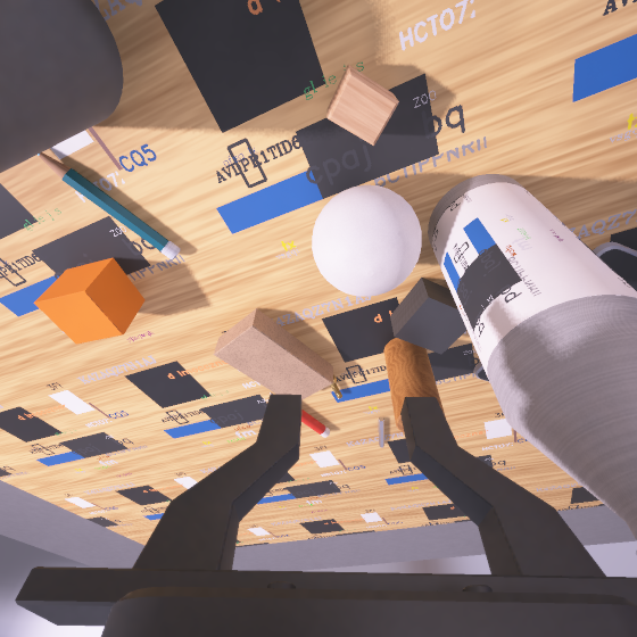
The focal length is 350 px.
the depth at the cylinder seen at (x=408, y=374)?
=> about 0.283 m
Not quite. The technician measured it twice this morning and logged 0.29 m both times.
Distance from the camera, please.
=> 0.29 m
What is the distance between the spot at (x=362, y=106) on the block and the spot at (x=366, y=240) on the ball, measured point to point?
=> about 0.068 m
